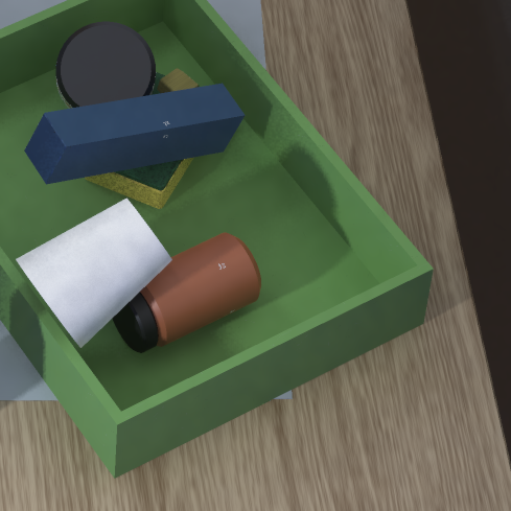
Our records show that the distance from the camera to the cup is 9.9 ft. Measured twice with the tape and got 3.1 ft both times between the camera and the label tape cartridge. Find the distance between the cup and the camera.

9.9 ft

